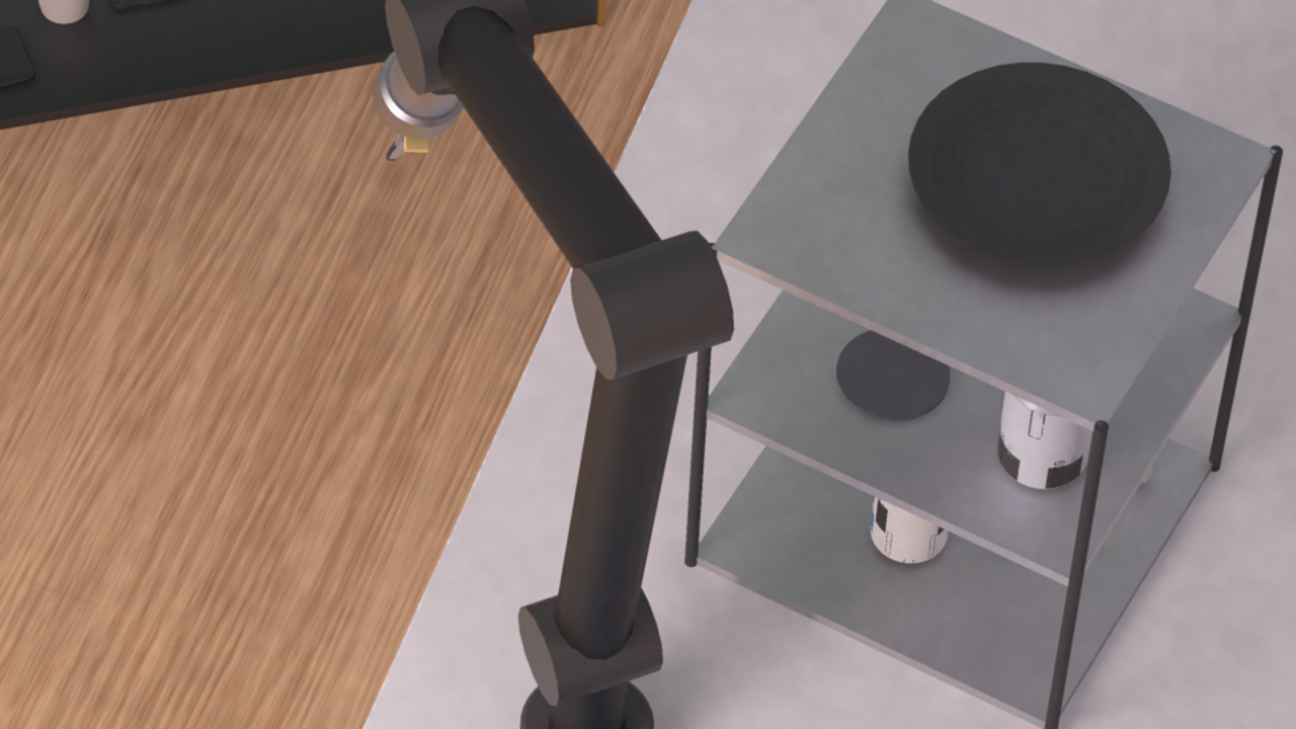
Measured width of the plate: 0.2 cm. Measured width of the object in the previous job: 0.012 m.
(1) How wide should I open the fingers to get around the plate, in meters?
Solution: That 0.2 cm doesn't fit this picture. I'd estimate 0.2 m.
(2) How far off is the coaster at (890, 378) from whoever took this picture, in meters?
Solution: 4.4 m
